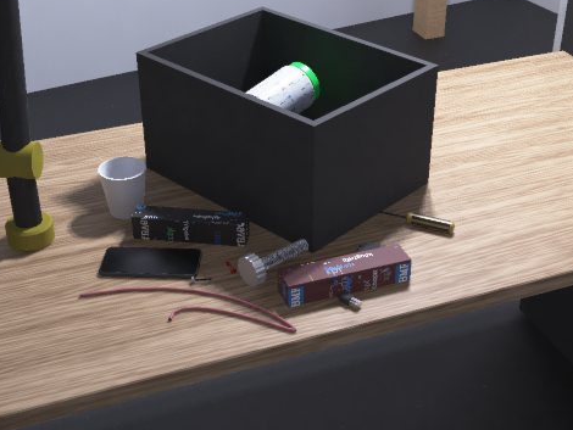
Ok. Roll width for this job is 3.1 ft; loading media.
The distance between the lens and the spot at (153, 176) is 6 ft.
